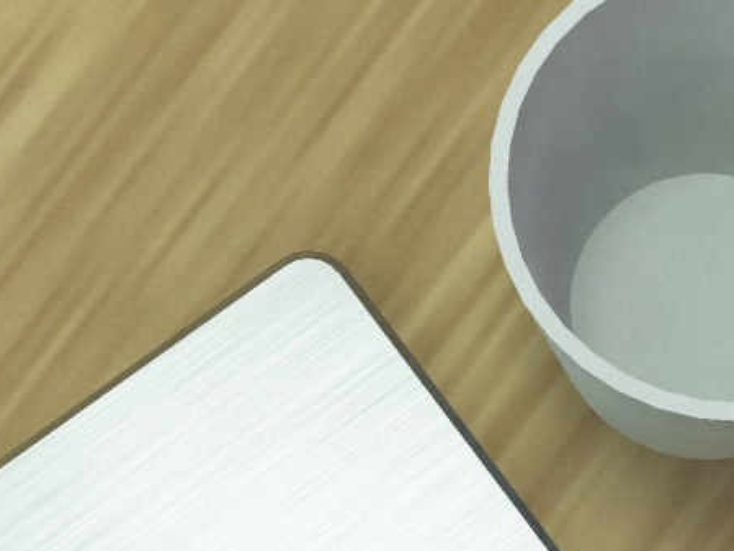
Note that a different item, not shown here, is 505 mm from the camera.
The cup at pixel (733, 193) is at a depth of 737 mm.
